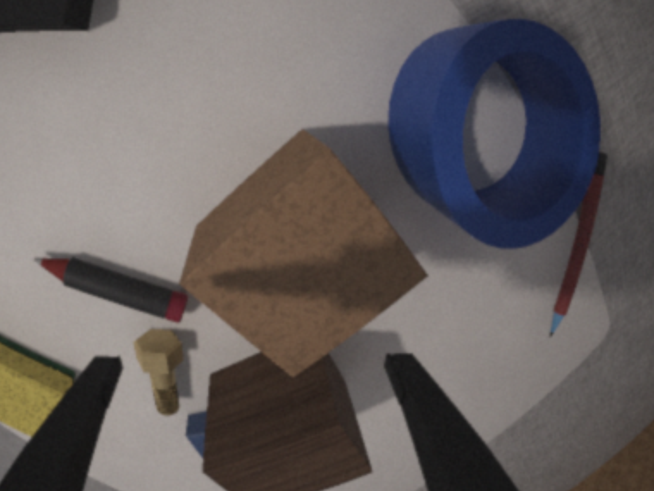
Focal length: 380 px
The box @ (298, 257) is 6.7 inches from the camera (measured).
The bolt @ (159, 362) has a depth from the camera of 9.2 inches.
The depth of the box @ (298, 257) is 6.7 inches.
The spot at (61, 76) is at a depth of 6.9 inches.
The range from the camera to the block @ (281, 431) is 8.2 inches.
